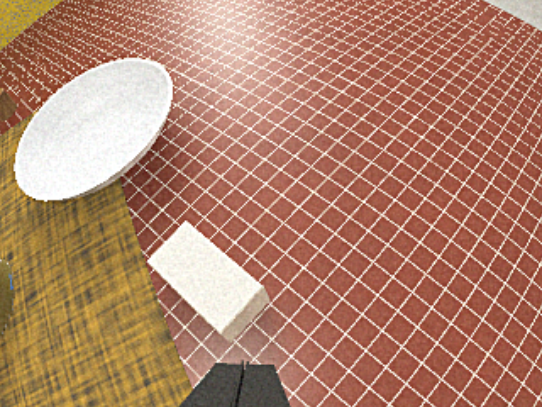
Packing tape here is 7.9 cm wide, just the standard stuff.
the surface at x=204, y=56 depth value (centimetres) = 33.7
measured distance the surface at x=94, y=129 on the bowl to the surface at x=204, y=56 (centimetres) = 11.8
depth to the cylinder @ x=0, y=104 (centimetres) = 33.9
